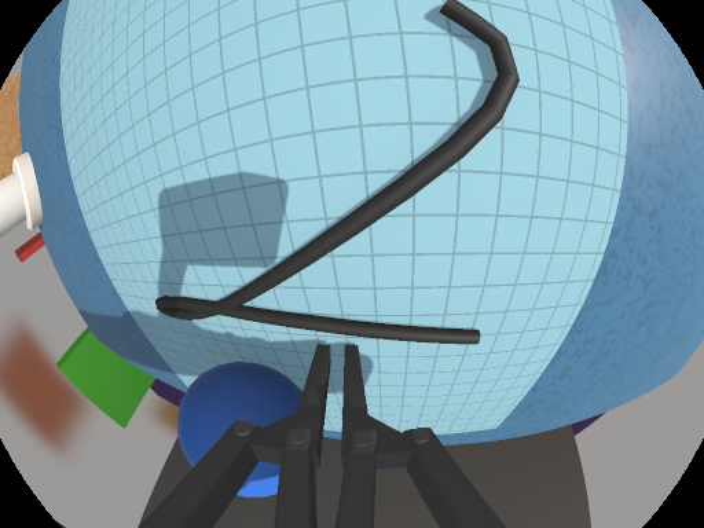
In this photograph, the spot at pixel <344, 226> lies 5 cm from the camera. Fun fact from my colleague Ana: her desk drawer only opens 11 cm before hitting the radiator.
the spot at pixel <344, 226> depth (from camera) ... 5 cm
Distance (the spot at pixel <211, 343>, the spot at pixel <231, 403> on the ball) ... 4 cm
